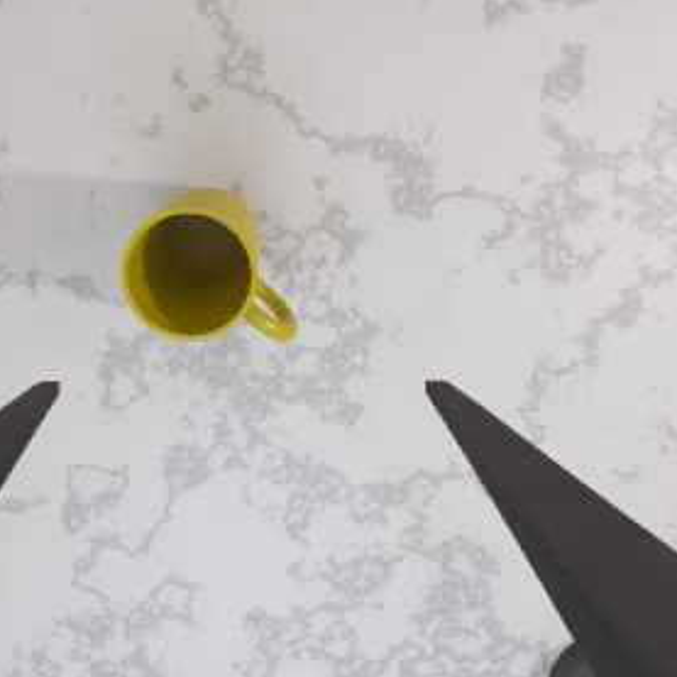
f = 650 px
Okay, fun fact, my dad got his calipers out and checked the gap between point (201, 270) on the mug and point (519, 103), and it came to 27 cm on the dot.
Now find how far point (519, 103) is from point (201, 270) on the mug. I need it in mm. 270 mm.
